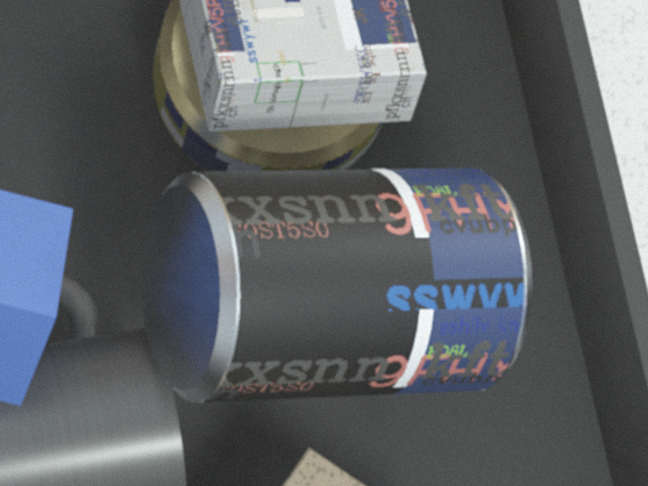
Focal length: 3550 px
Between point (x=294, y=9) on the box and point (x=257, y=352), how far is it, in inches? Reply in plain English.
My estimate is 5.5 inches.

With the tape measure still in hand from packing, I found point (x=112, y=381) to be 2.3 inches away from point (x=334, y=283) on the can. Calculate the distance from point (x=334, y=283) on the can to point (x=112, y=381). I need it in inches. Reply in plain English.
It comes to 2.3 inches.

